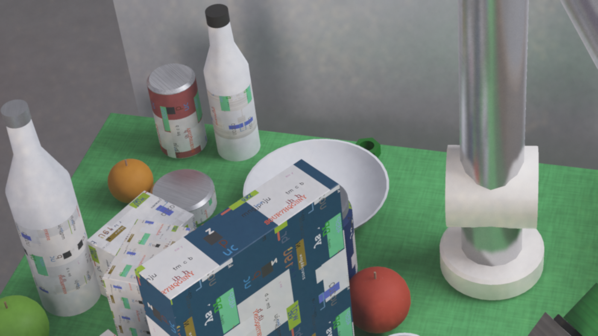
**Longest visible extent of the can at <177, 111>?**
0.13 m.

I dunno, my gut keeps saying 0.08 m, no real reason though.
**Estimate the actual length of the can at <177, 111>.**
0.13 m.

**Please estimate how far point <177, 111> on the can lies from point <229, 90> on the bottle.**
0.08 m.

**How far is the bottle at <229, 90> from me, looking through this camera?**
1.71 m.

